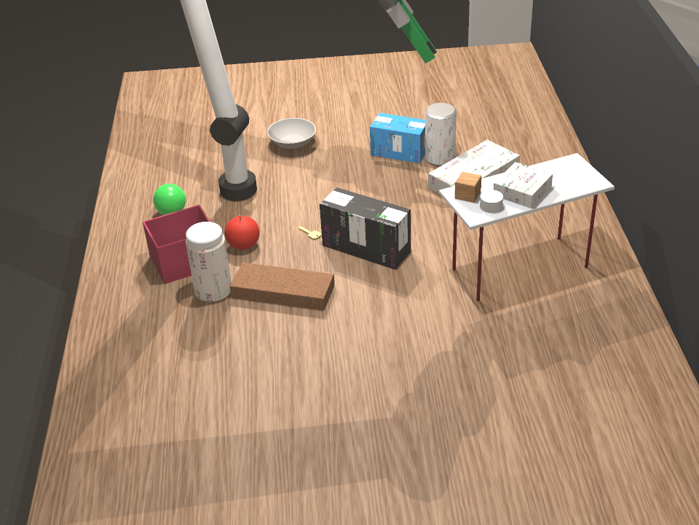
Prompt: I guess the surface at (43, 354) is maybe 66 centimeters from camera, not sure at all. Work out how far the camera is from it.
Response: 265 centimeters

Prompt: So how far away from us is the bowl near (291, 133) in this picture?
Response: 230 centimeters

